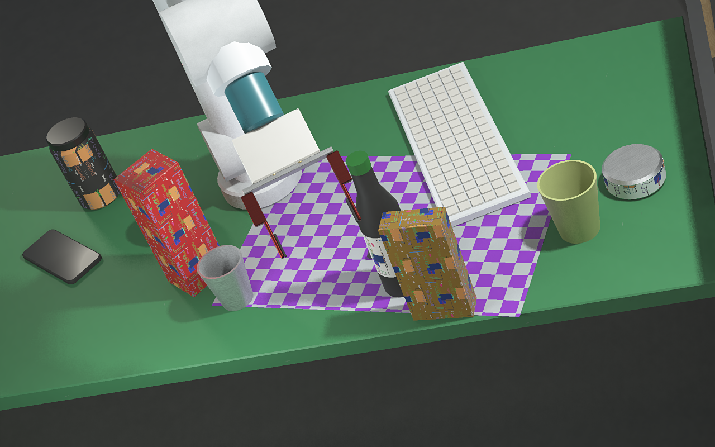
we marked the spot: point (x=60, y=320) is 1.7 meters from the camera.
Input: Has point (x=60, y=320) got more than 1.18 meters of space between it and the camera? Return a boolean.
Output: True
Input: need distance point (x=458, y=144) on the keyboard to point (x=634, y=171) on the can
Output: 0.23 meters.
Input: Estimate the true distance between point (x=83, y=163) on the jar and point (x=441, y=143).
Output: 0.44 meters.
